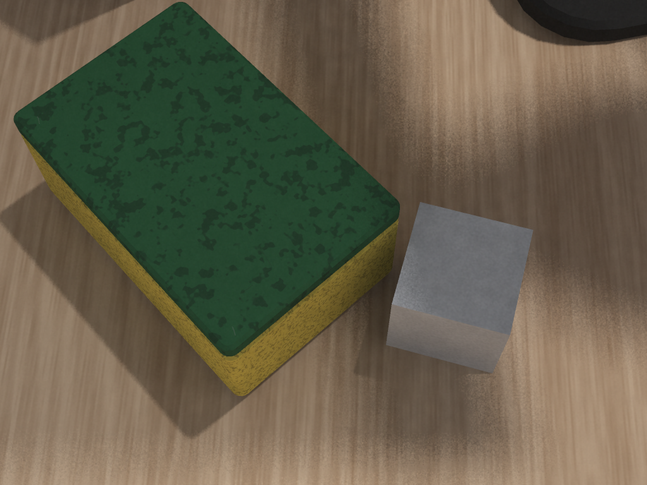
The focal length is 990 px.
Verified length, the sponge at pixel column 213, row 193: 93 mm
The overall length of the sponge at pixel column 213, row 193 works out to 93 mm.
